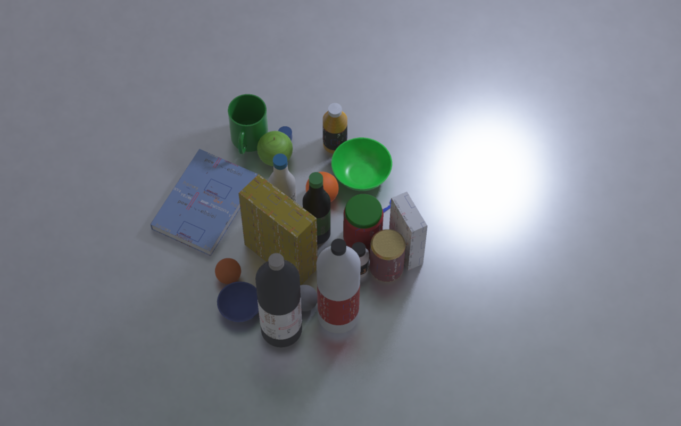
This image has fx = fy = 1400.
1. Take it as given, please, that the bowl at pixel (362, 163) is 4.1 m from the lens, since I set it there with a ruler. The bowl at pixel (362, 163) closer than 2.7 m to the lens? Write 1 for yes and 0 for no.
0
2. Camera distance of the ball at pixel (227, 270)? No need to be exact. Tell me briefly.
3.9 m from the camera.
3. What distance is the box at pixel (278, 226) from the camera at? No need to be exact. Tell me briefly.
The camera is 3.7 m from the box at pixel (278, 226).
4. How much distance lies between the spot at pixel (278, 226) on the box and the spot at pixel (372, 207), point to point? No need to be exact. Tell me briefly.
Straight line: 0.3 m.
